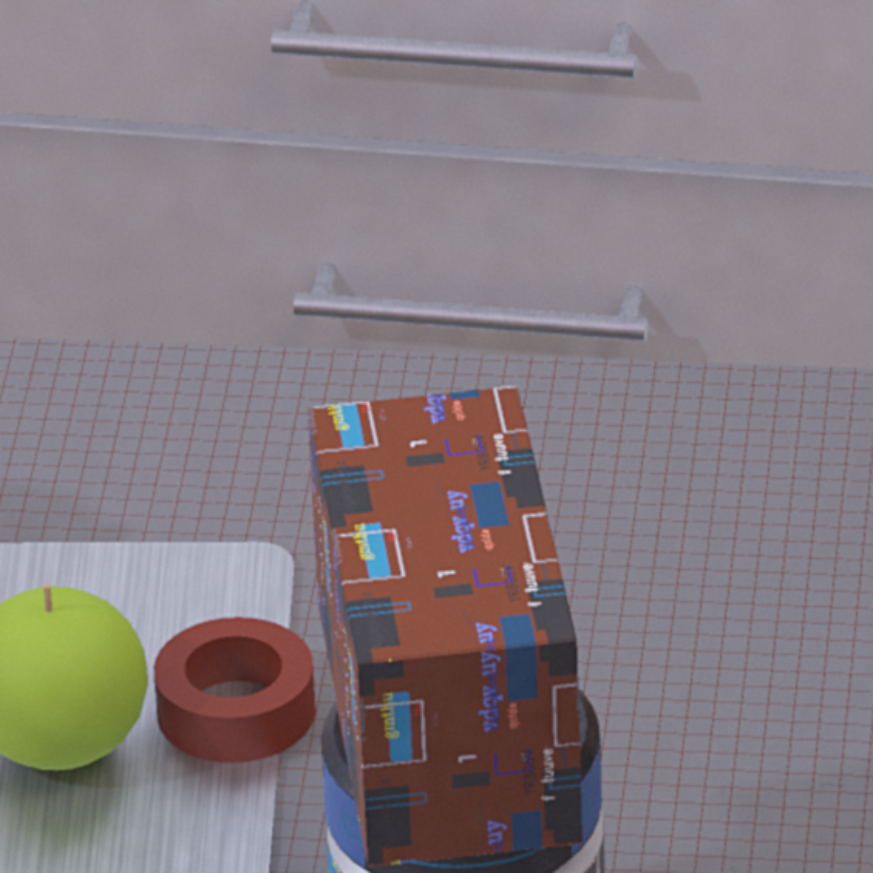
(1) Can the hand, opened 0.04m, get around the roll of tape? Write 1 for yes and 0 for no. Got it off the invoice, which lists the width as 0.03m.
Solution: 1
